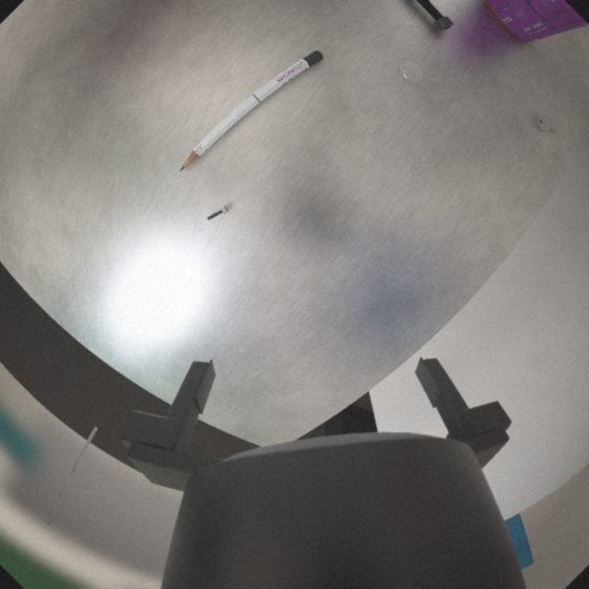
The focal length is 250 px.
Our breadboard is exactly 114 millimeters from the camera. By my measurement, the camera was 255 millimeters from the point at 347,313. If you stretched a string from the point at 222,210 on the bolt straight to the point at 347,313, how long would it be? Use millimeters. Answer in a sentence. A straight line from the point at 222,210 on the bolt to the point at 347,313 would be 160 millimeters long.
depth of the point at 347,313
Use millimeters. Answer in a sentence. The range from the camera to the point at 347,313 is 255 millimeters.
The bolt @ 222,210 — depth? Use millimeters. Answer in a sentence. The z-distance from the camera to the bolt @ 222,210 is 203 millimeters.
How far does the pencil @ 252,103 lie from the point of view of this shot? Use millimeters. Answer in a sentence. The camera sees the pencil @ 252,103 at a depth of 157 millimeters.
